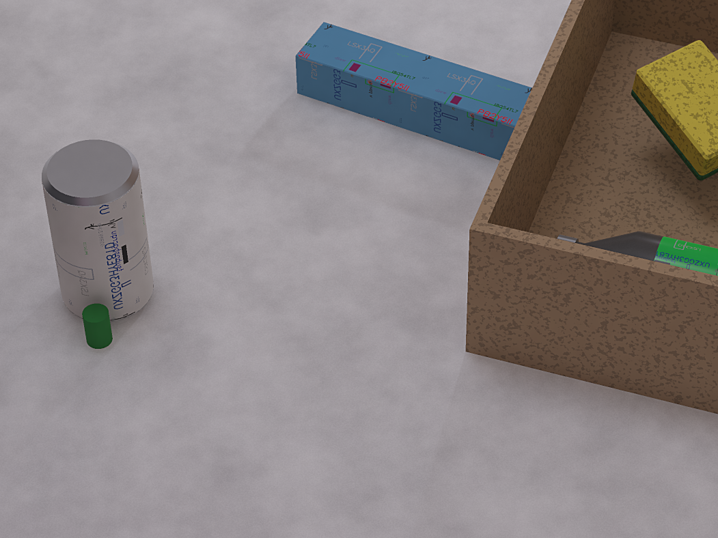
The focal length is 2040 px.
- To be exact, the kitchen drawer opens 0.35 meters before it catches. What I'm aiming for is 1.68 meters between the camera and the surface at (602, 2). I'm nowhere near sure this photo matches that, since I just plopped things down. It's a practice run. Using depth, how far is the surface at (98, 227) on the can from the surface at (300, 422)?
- 0.19 meters.
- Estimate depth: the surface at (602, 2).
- 1.58 meters.
